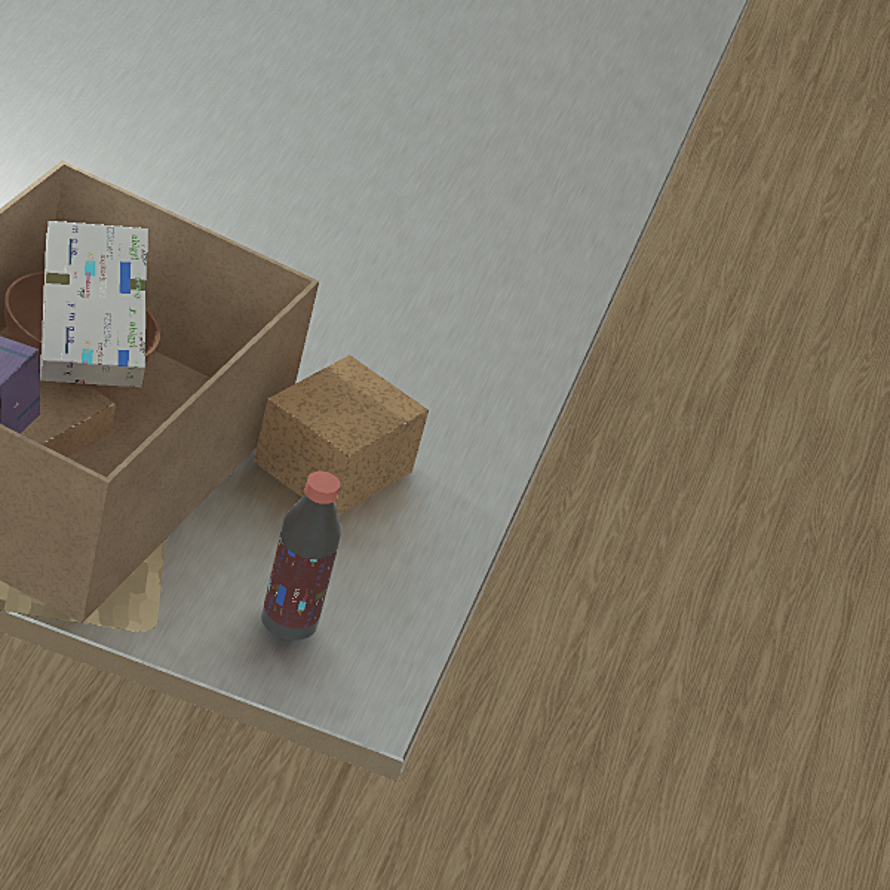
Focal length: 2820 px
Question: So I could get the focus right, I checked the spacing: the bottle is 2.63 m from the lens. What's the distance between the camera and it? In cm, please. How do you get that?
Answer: Depth = 263.0 cm (your figure)
No estimate is needed, so the answer is 263.0 cm.
